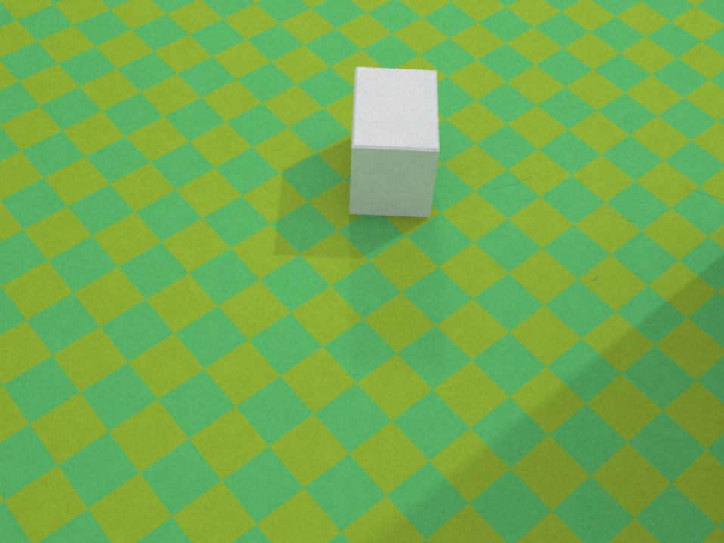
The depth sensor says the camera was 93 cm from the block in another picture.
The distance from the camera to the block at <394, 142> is 34 cm.
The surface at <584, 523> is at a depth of 30 cm.
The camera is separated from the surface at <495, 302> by 35 cm.
